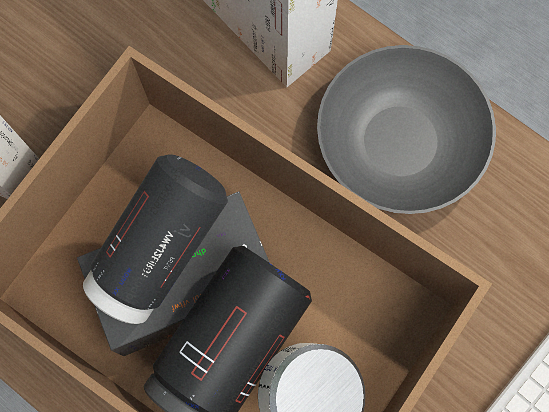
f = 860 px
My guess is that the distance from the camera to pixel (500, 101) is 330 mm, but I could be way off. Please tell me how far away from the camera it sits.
roughly 1805 mm
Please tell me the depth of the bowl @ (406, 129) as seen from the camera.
roughly 878 mm
